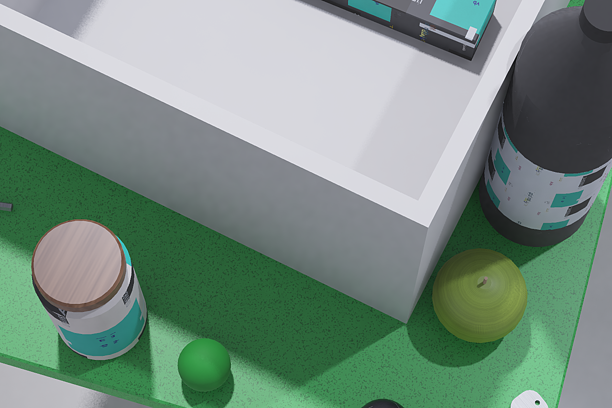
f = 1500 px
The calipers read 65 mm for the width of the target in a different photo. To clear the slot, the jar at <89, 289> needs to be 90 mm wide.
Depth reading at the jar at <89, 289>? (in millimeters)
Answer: 1015 mm
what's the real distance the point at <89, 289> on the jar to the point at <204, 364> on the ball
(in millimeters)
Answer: 125 mm
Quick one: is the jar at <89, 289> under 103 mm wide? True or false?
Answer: true
